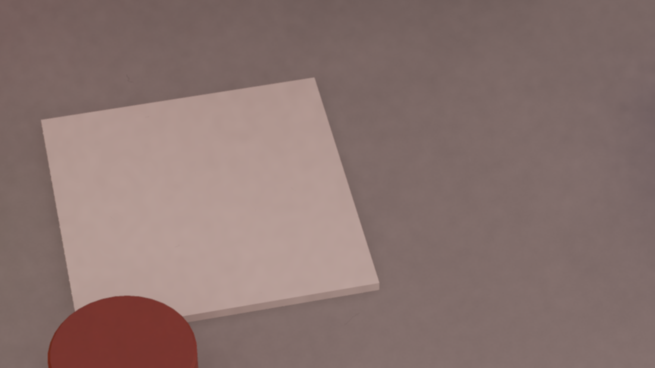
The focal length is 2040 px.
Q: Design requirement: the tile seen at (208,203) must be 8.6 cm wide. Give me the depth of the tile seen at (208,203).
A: 74.4 cm.
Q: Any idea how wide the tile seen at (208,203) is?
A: 10.6 cm.
